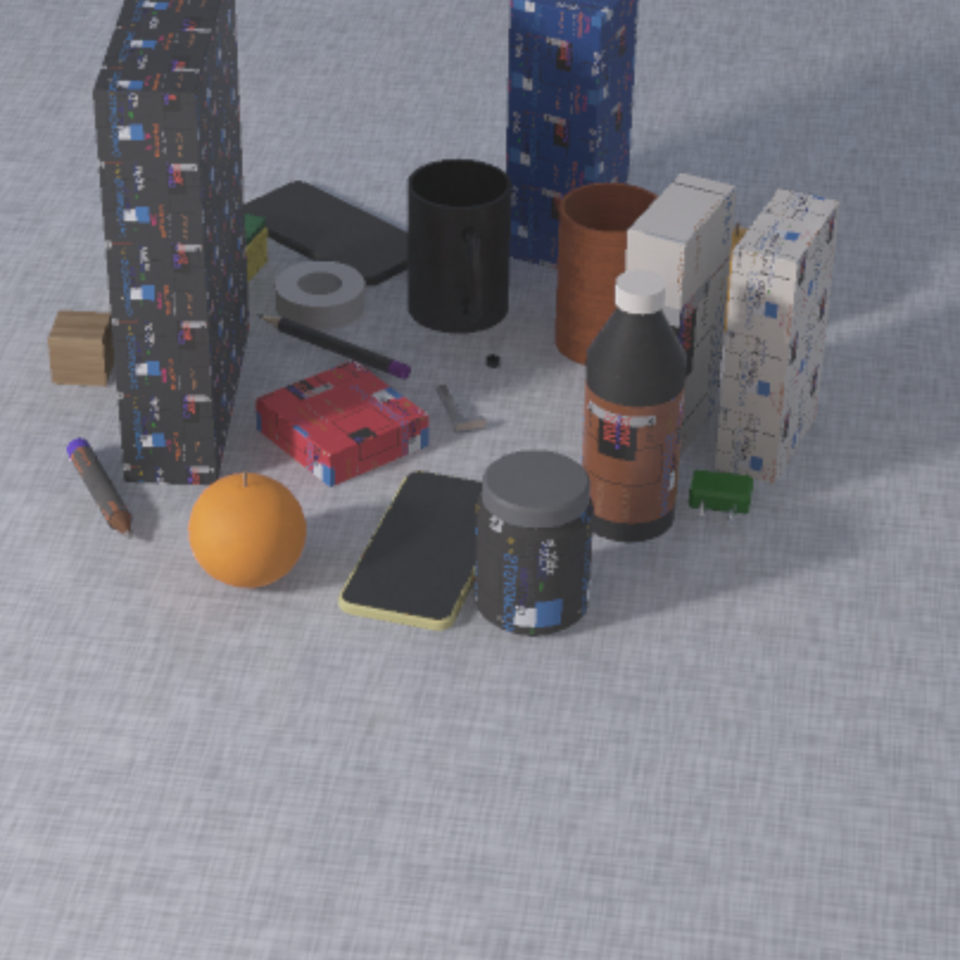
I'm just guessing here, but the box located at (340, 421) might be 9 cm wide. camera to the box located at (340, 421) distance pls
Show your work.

Real size ≈ 8.7 cm
Edge pixels: (281, 447), (401, 397)
Size in pixels = √((401 − 281)² + (447 − 397)²) = 130 px
Focal length ≈ 2600 px
Distance from the camera = focal length × real size ÷ size in pixels = 2600 × 8.7 ÷ 130 = 174.0 cm
